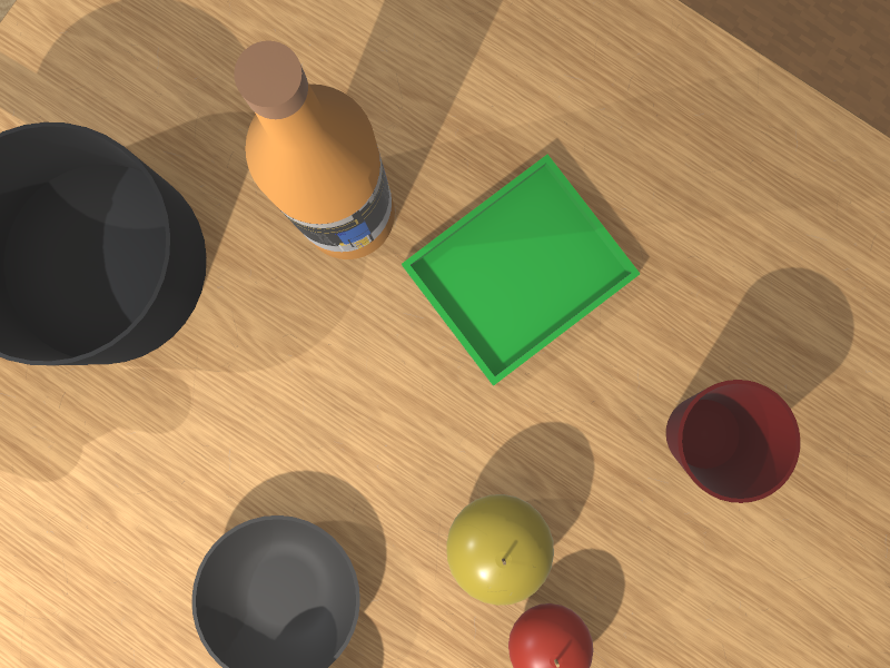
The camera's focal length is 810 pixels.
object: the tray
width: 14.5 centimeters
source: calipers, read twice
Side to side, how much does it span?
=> 14.5 centimeters.
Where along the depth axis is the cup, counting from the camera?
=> 64.6 centimeters.
